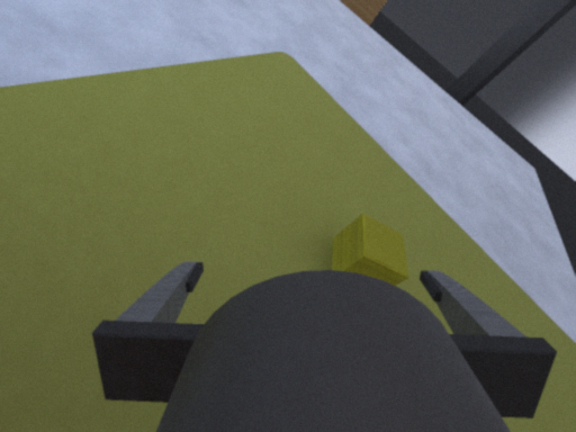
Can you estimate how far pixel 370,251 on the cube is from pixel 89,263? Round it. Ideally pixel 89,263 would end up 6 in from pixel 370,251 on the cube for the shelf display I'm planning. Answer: 7 in
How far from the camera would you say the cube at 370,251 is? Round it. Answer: 9 in
